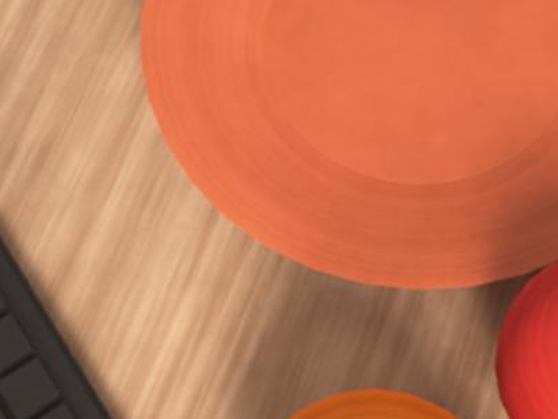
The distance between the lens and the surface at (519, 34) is 43.4 cm.
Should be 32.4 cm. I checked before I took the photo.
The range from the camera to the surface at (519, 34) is 32.4 cm.
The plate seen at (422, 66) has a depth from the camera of 32.2 cm.
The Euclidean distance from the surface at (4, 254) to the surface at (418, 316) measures 11.2 cm.
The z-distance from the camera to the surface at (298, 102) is 32.1 cm.
